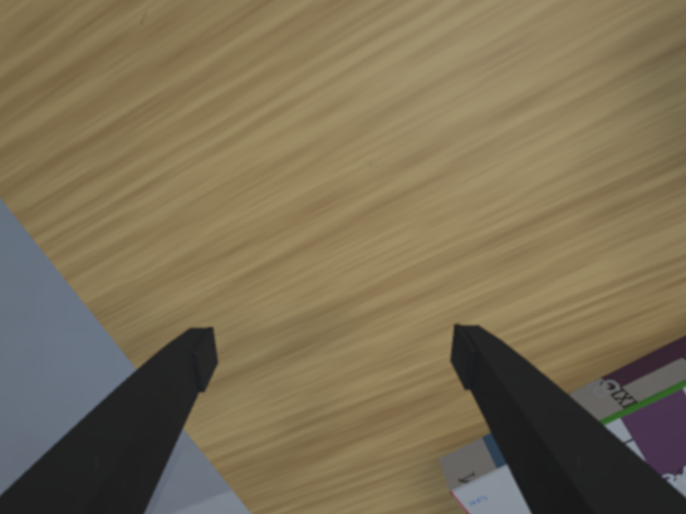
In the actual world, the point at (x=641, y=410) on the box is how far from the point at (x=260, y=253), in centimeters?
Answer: I get 18.2 cm.
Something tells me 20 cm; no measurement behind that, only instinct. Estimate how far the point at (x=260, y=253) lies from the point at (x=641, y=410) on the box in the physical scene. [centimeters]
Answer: It's about 18.2 cm.
